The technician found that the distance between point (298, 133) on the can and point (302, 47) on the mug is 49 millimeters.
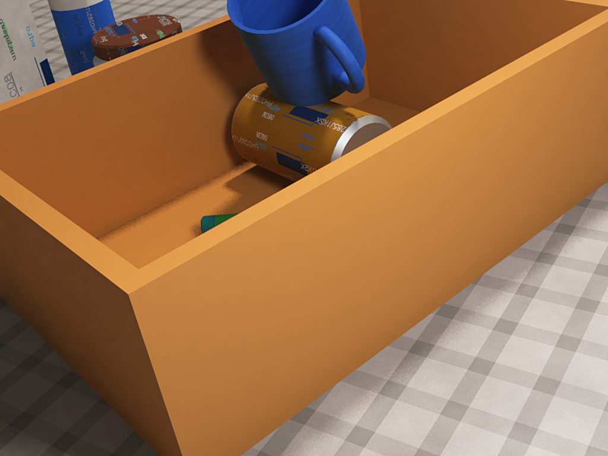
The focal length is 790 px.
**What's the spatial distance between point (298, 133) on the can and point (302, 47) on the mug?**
49 millimeters

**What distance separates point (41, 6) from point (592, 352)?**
About 772 millimeters

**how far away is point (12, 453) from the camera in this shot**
About 316 millimeters

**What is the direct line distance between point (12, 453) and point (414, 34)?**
About 329 millimeters

